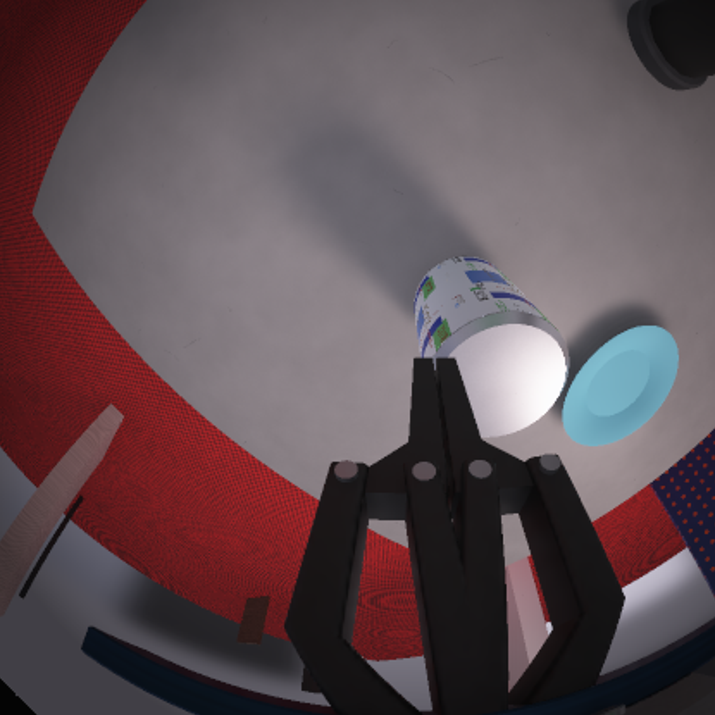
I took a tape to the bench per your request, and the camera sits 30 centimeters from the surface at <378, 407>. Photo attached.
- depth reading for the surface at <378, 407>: 30 centimeters.
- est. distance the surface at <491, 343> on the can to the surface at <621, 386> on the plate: 24.1 centimeters.
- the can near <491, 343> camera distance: 13.8 centimeters.
